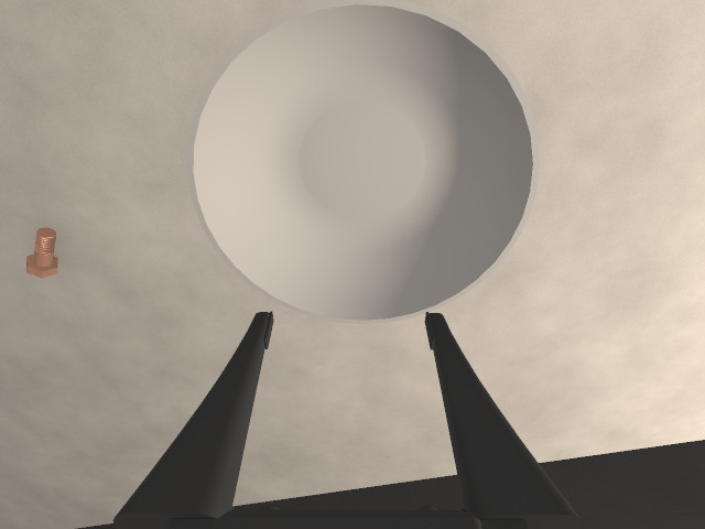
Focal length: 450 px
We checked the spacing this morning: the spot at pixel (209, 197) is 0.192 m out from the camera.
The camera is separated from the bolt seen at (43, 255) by 0.235 m.
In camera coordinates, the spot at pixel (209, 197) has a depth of 0.192 m.
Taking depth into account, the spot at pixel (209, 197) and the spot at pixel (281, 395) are 0.168 m apart.
